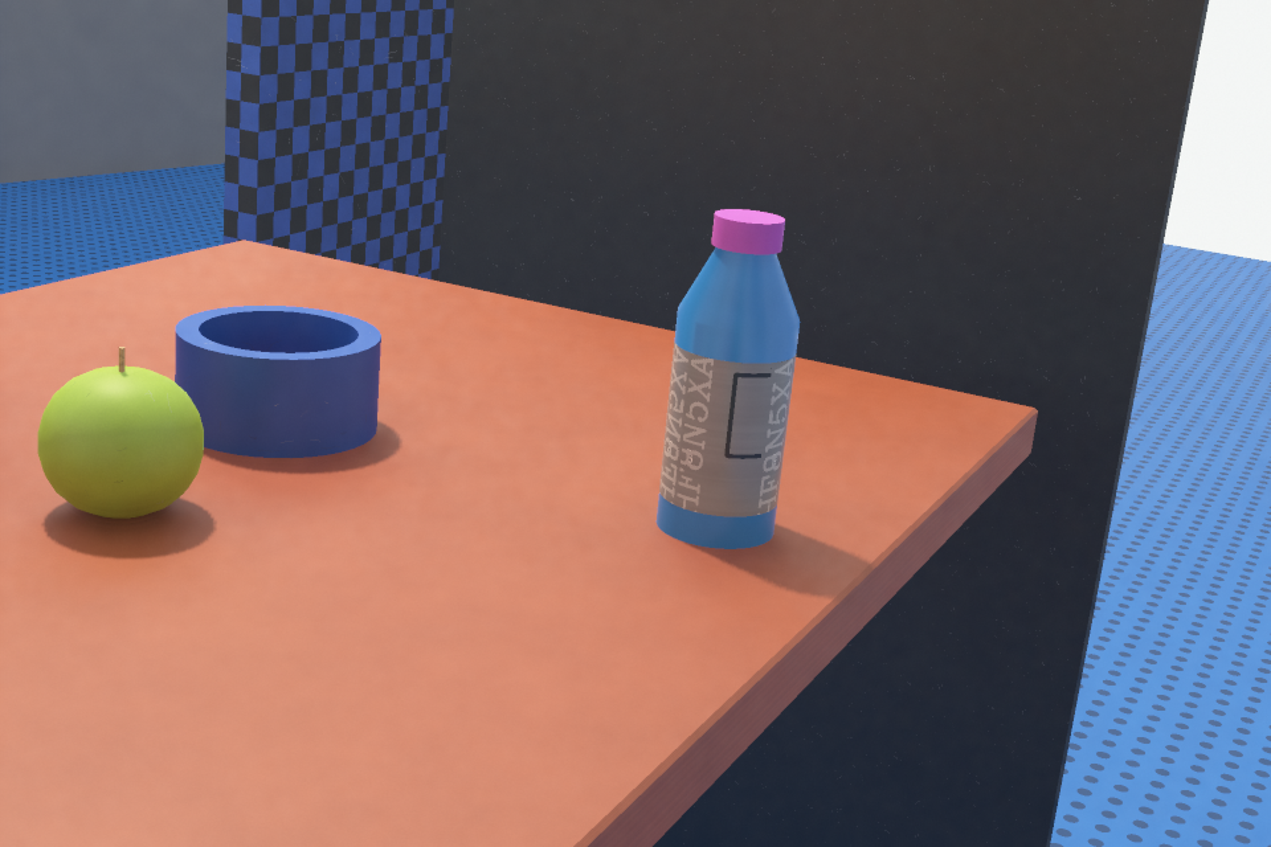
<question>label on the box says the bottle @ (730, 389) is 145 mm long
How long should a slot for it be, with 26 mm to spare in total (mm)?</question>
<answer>171 mm</answer>
